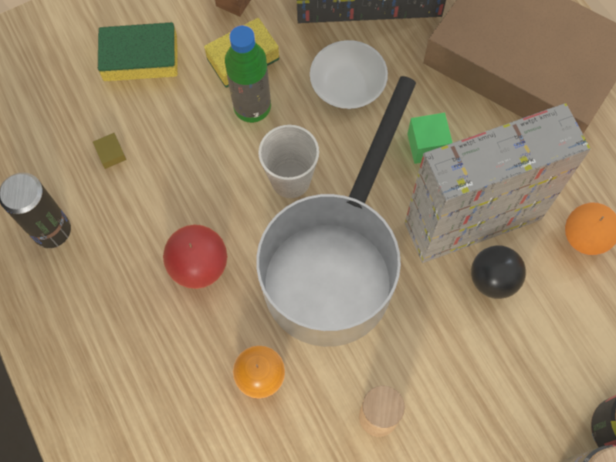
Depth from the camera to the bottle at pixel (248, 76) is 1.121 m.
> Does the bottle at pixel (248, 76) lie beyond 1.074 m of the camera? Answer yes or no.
Yes.
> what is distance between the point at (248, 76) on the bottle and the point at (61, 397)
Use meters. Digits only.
0.493
